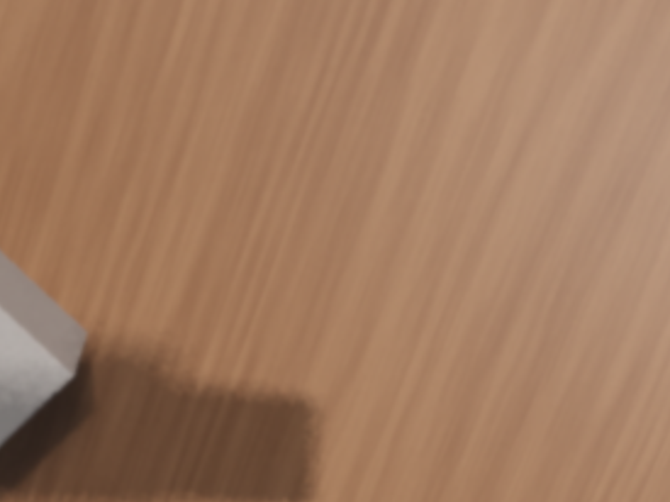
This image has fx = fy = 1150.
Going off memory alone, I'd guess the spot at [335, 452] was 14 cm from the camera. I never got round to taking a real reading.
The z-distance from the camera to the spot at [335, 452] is 21 cm.
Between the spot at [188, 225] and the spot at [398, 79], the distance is 4 cm.
